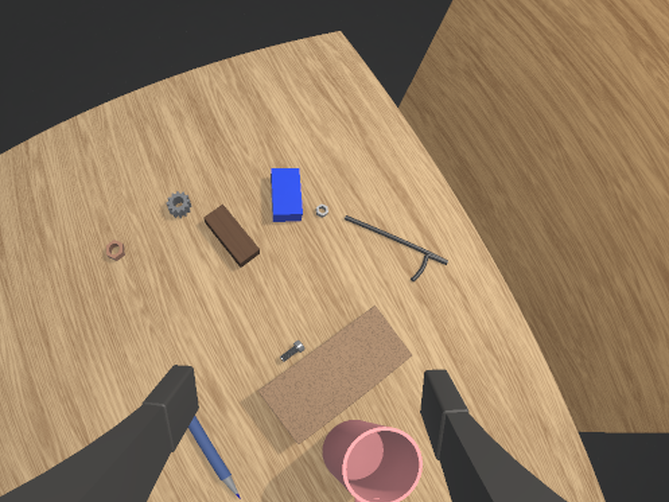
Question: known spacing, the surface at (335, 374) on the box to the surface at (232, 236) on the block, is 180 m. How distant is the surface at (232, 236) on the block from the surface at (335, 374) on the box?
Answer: 180 m can't be right. It looks like about 180 millimetres.

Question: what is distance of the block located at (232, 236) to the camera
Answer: Its depth is about 433 millimetres.

